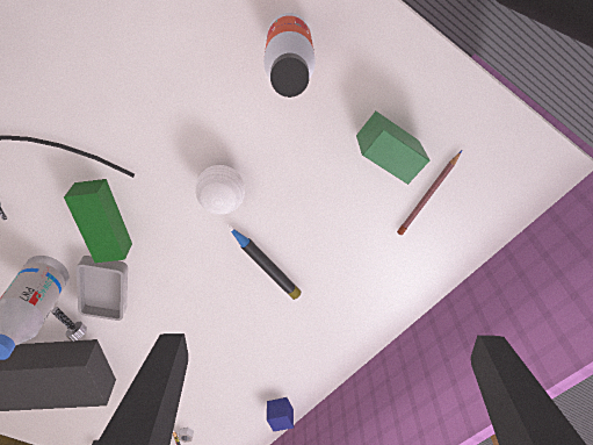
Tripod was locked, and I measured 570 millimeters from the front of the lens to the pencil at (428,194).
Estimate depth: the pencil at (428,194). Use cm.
57 centimeters.
